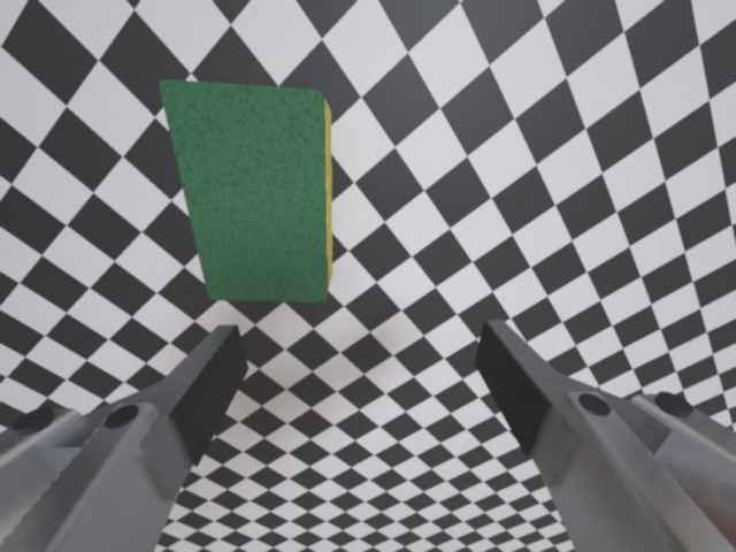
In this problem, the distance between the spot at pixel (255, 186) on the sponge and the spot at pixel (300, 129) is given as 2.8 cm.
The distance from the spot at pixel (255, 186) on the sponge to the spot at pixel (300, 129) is 2.8 cm.
